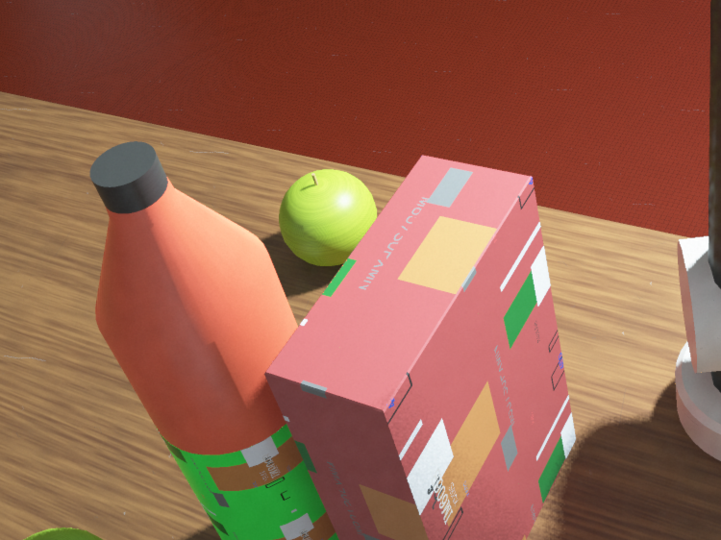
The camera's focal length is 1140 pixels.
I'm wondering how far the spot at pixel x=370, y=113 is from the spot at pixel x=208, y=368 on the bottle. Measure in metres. around 1.658 m
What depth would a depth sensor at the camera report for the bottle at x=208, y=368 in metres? around 0.529 m
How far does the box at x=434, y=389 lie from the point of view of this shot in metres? around 0.518 m
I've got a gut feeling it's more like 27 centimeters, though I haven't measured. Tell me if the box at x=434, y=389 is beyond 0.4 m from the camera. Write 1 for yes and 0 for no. 1
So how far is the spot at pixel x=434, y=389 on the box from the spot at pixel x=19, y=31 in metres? around 2.4 m
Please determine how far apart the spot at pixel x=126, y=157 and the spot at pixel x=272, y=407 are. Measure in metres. around 0.147 m
